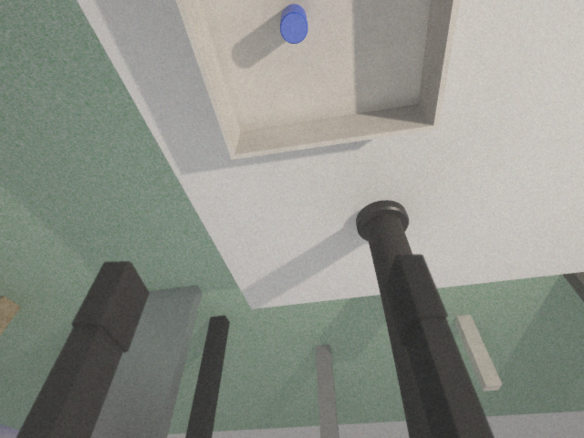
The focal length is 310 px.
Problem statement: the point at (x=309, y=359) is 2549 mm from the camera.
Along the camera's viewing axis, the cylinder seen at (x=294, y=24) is 312 mm out.
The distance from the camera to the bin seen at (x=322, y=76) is 388 mm.
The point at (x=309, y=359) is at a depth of 2549 mm.
